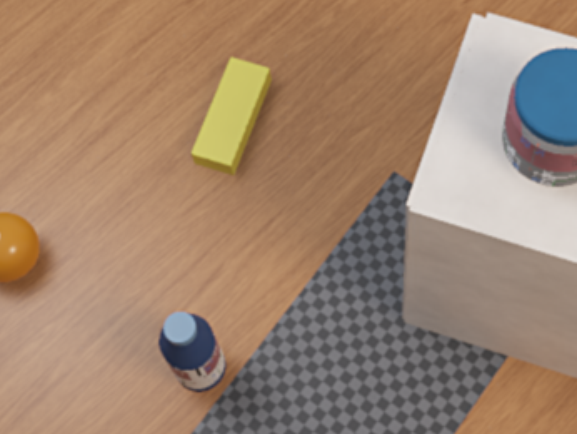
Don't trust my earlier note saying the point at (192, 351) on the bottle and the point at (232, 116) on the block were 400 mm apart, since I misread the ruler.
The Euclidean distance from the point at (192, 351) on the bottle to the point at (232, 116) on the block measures 310 mm.
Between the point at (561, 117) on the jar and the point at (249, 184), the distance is 540 mm.
